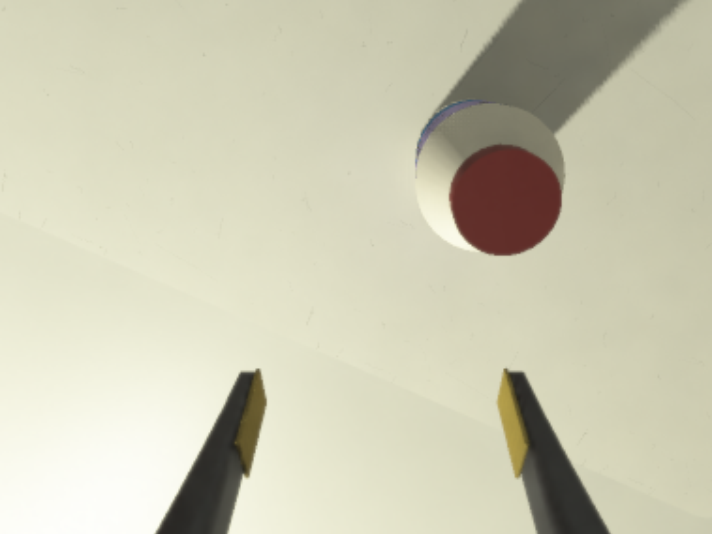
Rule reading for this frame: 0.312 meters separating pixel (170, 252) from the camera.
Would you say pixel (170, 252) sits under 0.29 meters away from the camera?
No.
